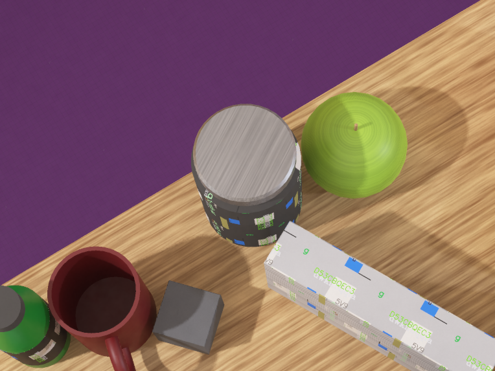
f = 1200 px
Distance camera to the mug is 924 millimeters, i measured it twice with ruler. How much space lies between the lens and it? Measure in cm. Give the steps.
Distance = 92.4 cm (from the question)
Answer: 92.4 cm
